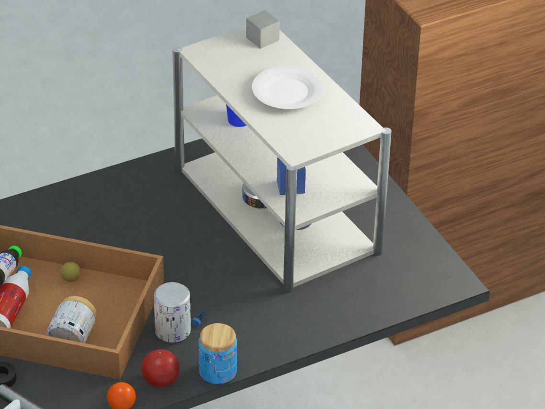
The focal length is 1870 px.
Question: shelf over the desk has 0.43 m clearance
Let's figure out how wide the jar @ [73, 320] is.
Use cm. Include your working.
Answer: Distance: about 381.7 cm
Edges: (55, 312), (91, 329)
Span in the image = sqrt((91 - 55)^2 + (329 - 312)^2) = 40 px
Actual span = distance * span in the image / focal length = 381.7 * 40 / 1870 = 8.2 cm
